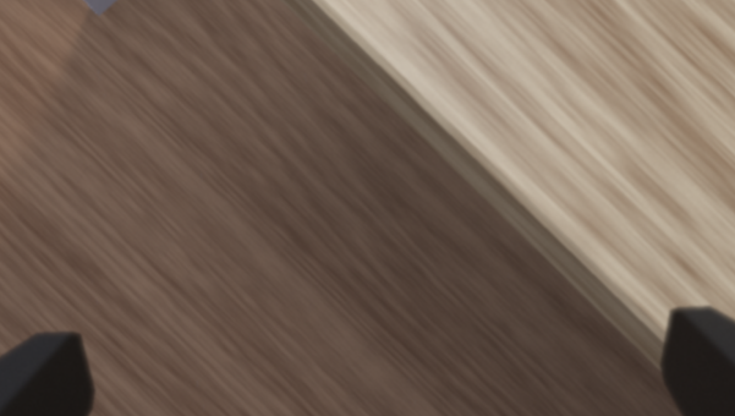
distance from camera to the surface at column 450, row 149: 204 mm
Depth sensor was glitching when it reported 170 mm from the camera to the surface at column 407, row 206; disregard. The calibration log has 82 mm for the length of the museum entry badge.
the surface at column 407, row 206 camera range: 1071 mm
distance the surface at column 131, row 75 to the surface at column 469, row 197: 569 mm
